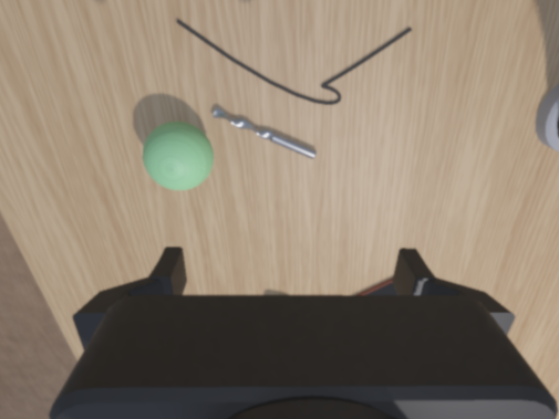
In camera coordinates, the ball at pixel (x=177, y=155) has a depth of 32.8 cm.
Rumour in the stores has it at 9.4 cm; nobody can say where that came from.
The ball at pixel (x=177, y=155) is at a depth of 32.8 cm.
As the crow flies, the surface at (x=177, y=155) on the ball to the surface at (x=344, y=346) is 27.4 cm.
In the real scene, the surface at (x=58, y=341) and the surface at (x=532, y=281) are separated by 195.6 cm, point to point.
